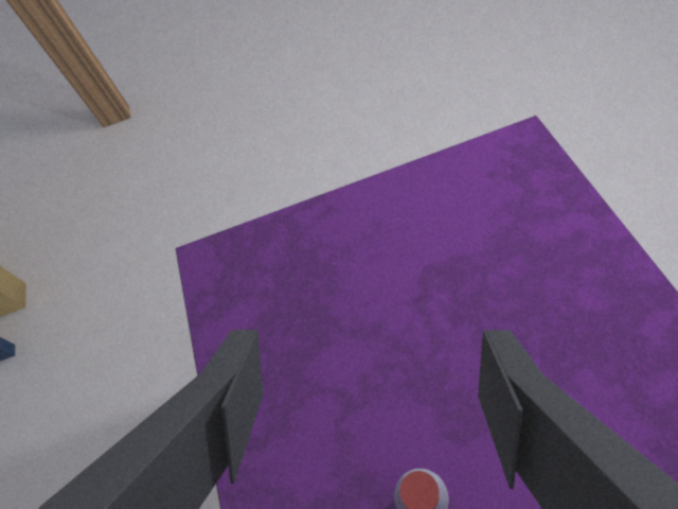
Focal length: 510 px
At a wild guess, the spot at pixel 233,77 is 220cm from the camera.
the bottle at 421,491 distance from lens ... 40cm
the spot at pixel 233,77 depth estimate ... 209cm
